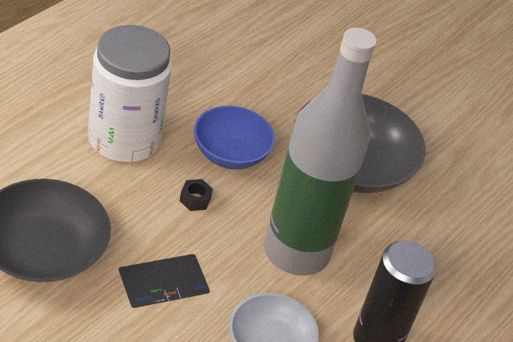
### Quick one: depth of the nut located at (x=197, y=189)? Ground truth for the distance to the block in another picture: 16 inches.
~48 inches

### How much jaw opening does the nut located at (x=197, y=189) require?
~1.3 inches

